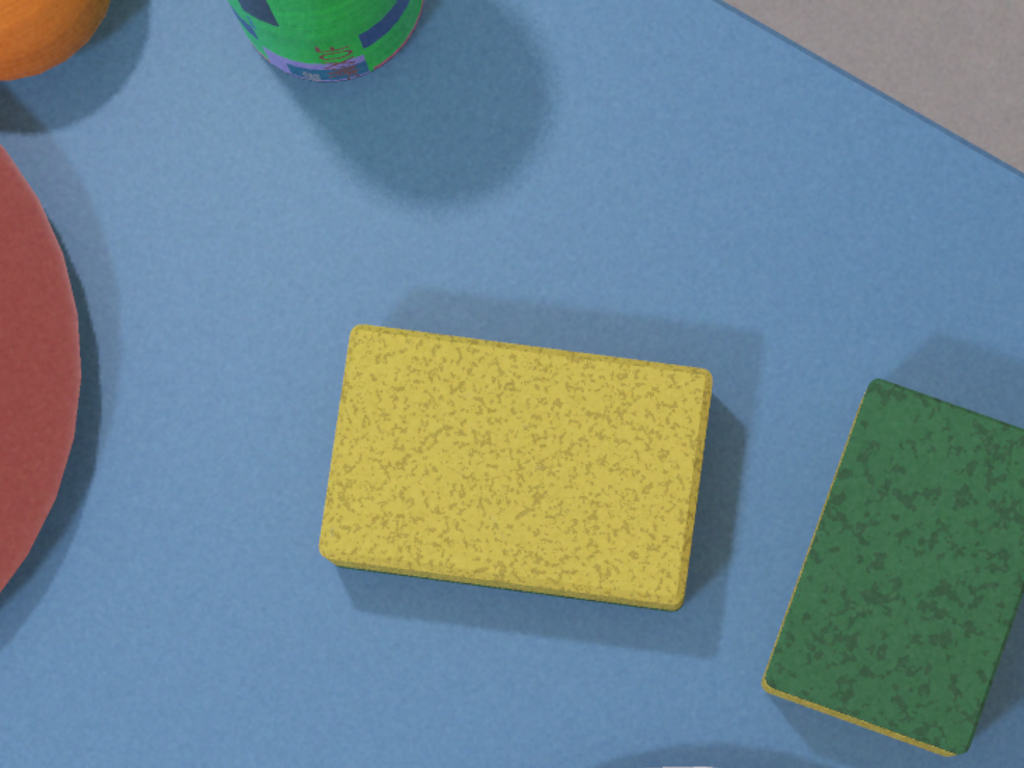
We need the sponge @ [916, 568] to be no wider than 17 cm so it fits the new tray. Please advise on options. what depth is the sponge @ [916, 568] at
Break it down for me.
Physical size ≈ 5.6 cm
Opposite edges: (814, 532), (1018, 605)
Apparent size = √((1018 - 814)² + (605 - 532)²) = 217 px
Focal length ≈ 2760 px
Distance = focal length · physical size / apparent size = 2760 · 5.6 / 217 = 71.2 cm
